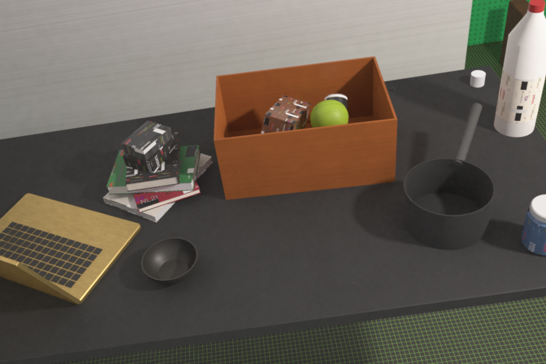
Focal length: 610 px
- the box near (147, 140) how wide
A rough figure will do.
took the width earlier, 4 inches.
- 4 inches
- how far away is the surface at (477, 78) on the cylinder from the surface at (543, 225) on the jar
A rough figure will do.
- ~23 inches
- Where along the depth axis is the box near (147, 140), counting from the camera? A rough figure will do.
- ~54 inches
